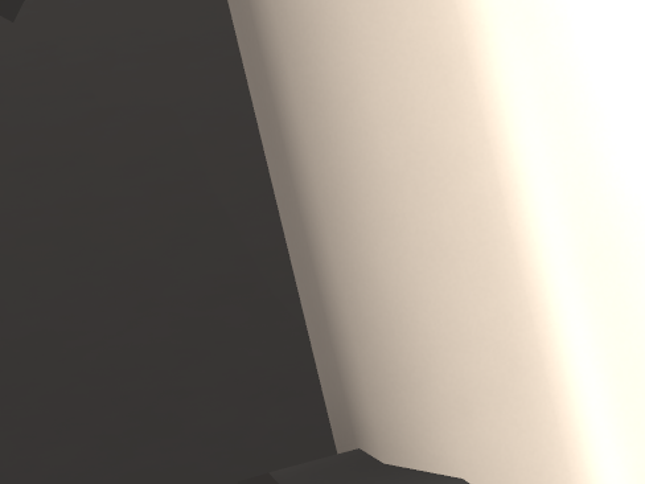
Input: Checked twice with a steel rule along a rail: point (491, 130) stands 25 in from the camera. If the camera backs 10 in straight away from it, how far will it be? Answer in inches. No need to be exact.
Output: That would be 35 in.
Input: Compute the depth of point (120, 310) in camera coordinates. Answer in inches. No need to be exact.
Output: That's 150 in.
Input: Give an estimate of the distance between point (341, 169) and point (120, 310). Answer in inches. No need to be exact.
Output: 125 in
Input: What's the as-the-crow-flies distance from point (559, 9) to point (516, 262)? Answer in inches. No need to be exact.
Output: Straight line: 2 in.
